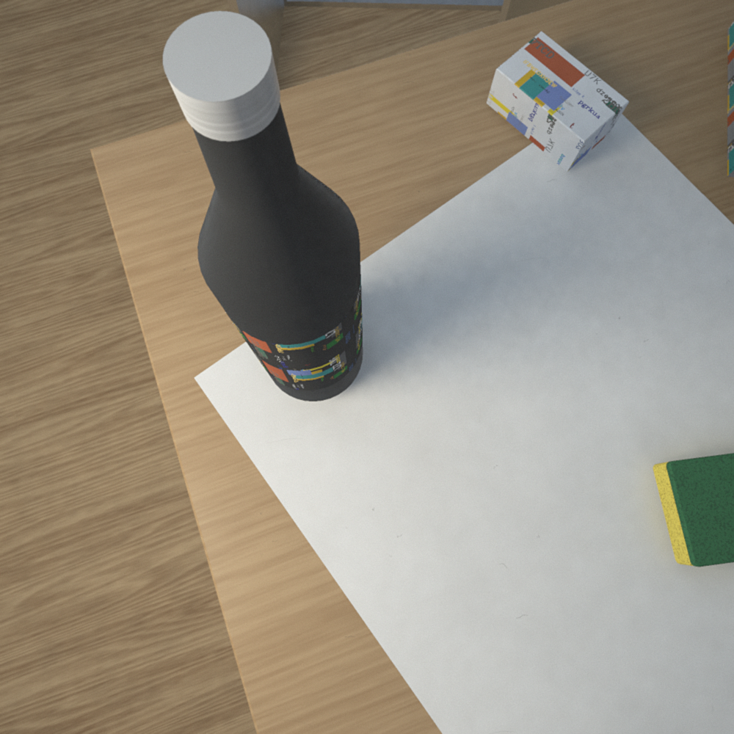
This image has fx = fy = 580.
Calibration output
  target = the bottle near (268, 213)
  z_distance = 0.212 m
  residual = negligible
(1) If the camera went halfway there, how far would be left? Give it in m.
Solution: That would be 0.106 m.
